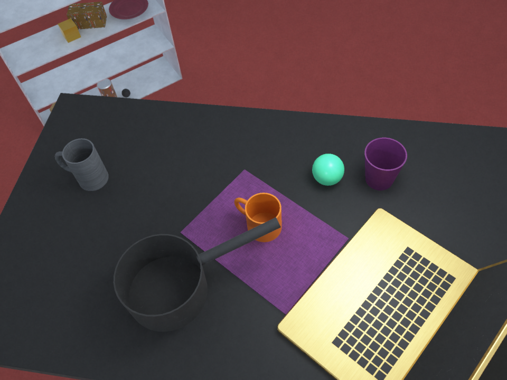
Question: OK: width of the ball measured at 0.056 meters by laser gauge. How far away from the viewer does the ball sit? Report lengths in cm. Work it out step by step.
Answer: Physical size ≈ 5.6 cm (from the question)
Edges: (312, 169), (344, 169)
Apparent size = 344 − 312 = 32 px
Focal length ≈ 510 px
Depth = focal length × physical size / apparent size = 510 × 5.6 / 32 = 89.2 cm
